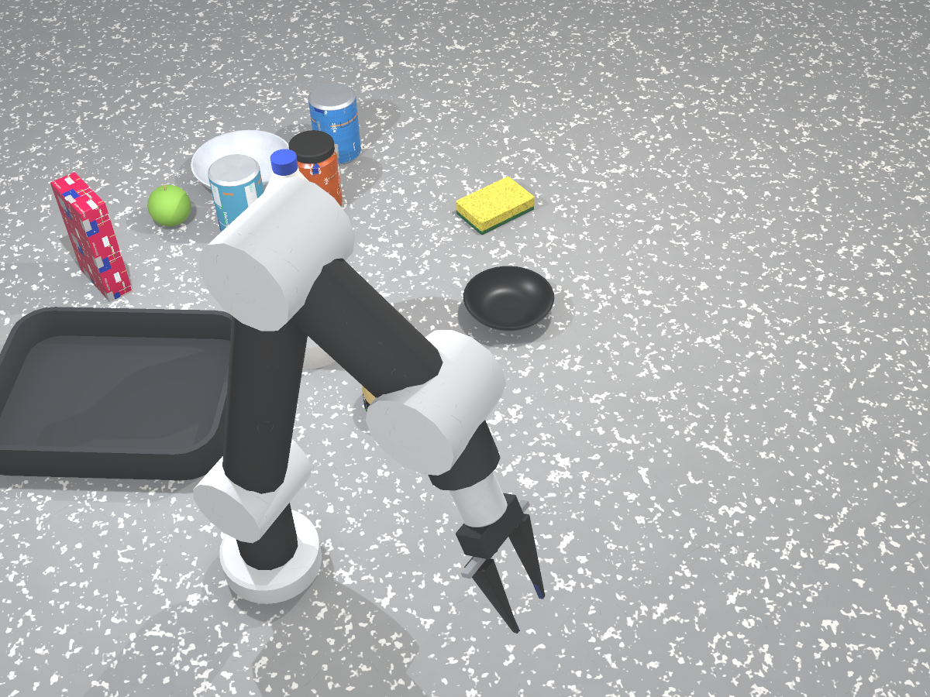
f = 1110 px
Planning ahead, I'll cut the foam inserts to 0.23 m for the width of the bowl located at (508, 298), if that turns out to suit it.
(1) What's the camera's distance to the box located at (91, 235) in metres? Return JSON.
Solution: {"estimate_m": 1.48}
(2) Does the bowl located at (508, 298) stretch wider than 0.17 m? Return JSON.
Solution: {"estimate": false}
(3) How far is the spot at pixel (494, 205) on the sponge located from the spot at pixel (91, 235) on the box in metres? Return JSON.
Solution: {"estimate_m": 0.58}
